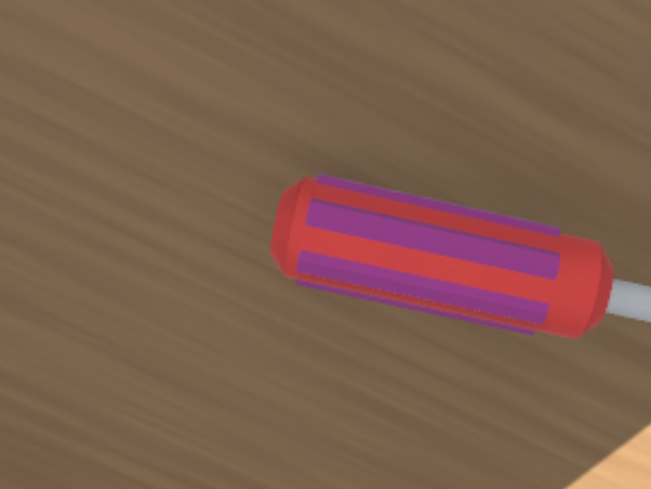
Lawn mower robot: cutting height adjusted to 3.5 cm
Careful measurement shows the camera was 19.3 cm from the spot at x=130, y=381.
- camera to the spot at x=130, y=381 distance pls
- 19.3 cm
